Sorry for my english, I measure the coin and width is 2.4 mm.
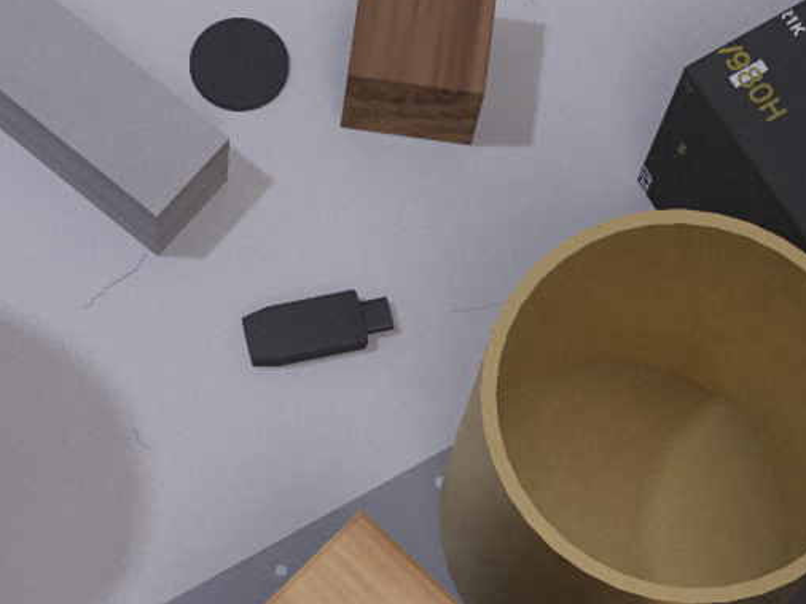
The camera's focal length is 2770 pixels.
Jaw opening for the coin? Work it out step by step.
2.4 mm can't be right, so I'll go by the picture.
Distance from the camera ≈ 67.5 cm
Opposite edges: (190, 64), (289, 64)
Size in pixels = 289 - 190 = 99 px
Physical size = distance from the camera · size in pixels / focal length = 67.5 · 99 / 2770 = 2.4 cm
